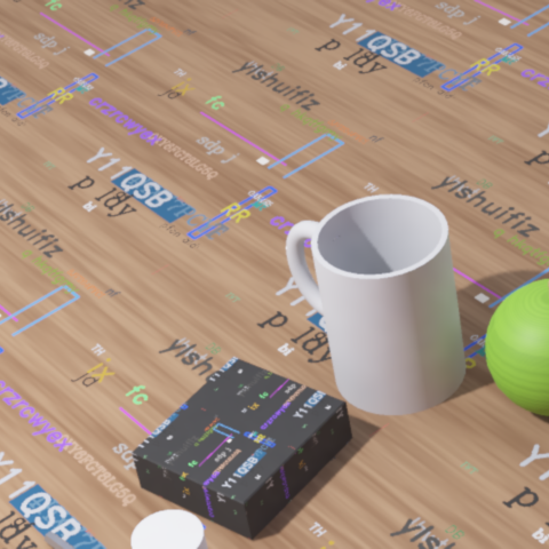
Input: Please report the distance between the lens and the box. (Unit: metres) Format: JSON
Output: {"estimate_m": 1.051}
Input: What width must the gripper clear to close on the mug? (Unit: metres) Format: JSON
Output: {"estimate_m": 0.073}
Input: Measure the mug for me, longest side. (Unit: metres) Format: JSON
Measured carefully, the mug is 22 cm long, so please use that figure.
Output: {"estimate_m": 0.22}
